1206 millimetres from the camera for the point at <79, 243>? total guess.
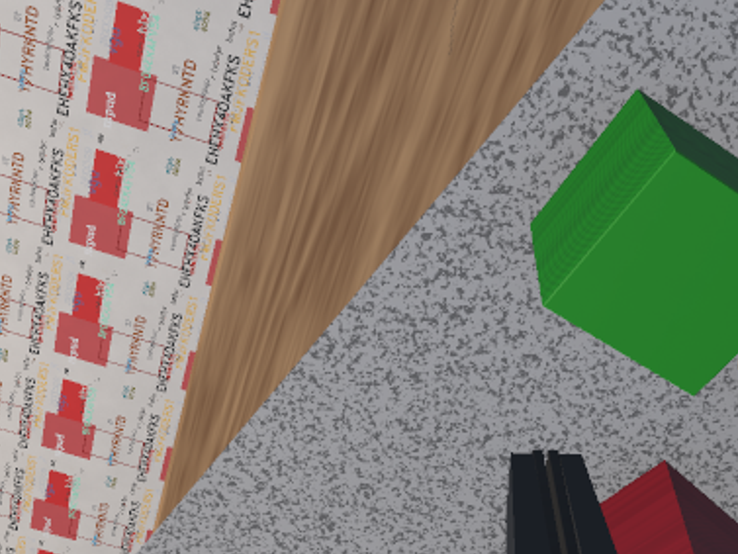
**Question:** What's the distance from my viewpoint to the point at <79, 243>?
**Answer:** Around 1269 millimetres

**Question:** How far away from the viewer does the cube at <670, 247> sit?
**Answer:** Around 234 millimetres

